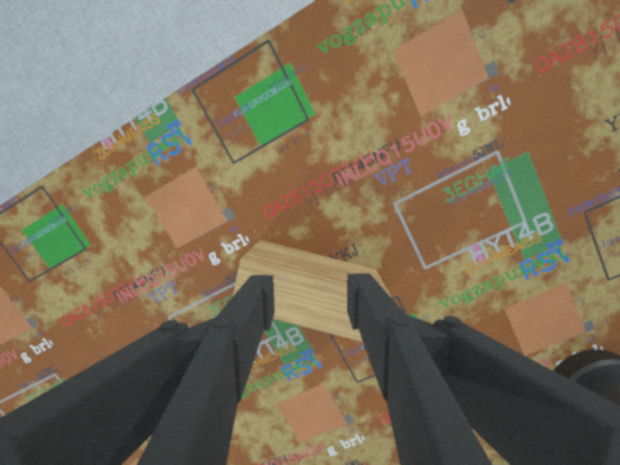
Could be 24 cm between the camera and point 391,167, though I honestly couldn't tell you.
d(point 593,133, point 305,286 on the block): 30 cm
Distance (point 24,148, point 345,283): 146 cm
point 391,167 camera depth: 26 cm
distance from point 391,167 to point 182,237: 23 cm
